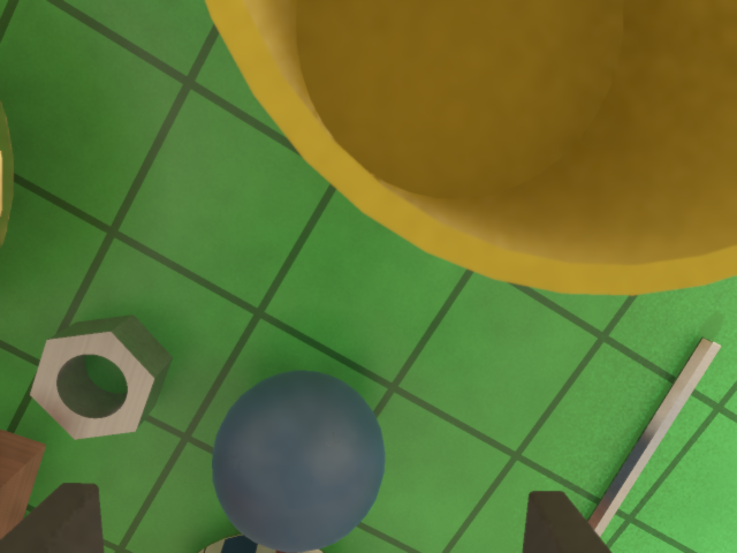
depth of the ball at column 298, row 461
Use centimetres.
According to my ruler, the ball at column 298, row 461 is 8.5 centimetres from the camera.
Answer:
8.5 centimetres
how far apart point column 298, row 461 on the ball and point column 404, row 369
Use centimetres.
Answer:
3.7 centimetres
